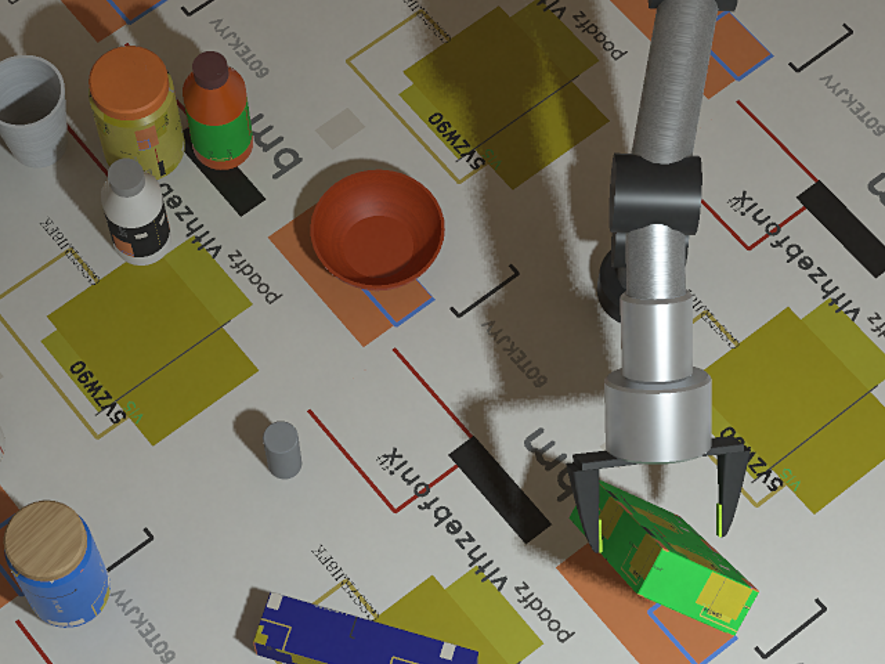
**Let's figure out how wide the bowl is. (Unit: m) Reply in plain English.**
Looks like 0.12 meters.

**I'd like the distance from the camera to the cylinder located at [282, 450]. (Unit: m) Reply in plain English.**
Roughly 1.69 meters.

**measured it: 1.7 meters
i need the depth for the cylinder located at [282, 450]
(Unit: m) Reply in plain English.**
The camera is 1.7 meters from the cylinder located at [282, 450].

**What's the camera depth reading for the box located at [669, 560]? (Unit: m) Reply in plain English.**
The camera is 1.44 meters from the box located at [669, 560].

